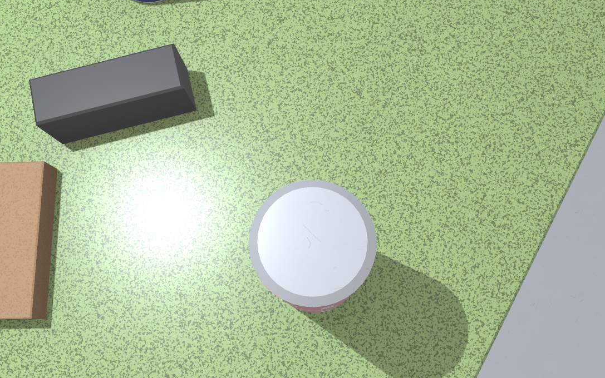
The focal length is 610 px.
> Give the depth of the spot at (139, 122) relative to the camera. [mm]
397
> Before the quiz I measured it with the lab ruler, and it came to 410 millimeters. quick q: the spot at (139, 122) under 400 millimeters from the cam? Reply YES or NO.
NO
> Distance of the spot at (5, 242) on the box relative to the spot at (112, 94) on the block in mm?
115
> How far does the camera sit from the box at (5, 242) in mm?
379
